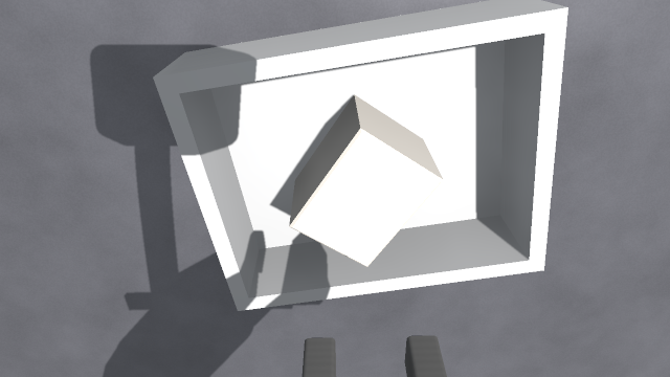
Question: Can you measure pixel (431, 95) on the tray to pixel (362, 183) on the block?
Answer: 57mm

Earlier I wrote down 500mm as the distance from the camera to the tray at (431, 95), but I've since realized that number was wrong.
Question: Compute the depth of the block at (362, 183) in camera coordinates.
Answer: 166mm

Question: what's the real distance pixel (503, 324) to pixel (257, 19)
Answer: 218mm

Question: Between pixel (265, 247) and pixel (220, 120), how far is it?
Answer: 72mm

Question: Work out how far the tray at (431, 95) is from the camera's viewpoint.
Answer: 193mm

